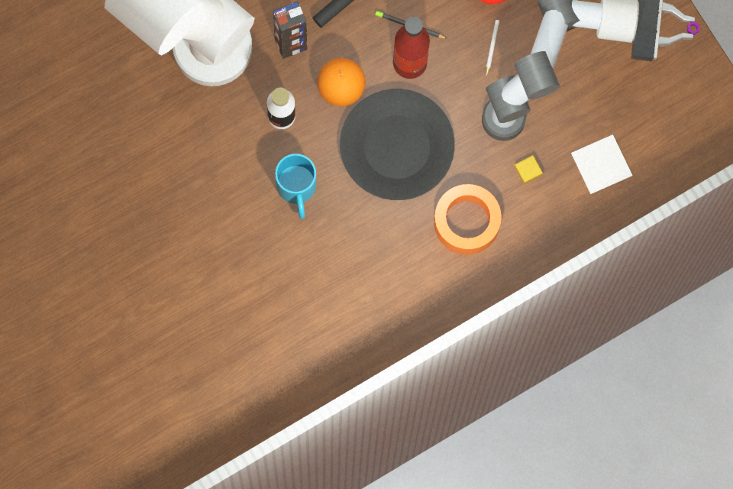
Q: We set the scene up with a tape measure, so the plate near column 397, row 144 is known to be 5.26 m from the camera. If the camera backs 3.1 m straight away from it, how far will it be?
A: 8.36 m
